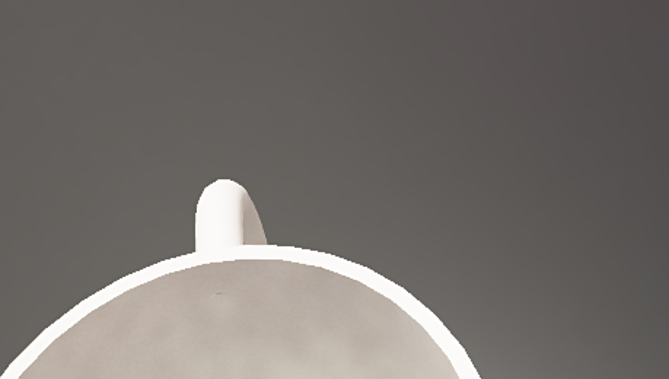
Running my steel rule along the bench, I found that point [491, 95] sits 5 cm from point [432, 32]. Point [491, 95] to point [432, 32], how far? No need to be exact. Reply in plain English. The stated value is 5 cm.
